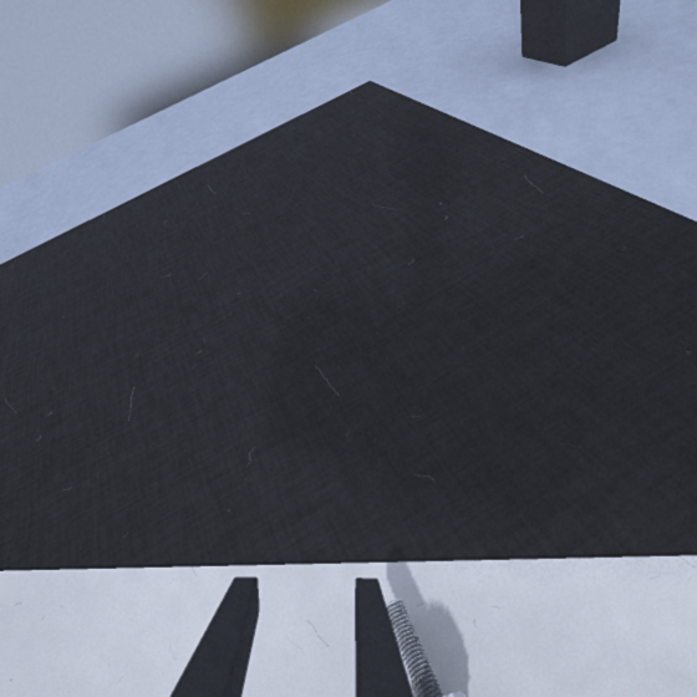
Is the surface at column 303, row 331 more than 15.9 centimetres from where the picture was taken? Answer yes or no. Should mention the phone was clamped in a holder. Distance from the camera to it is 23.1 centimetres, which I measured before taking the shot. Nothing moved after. Yes.
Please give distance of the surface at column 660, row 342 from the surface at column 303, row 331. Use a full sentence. In the real scene, the surface at column 660, row 342 and the surface at column 303, row 331 are separated by 14.4 centimetres, point to point.
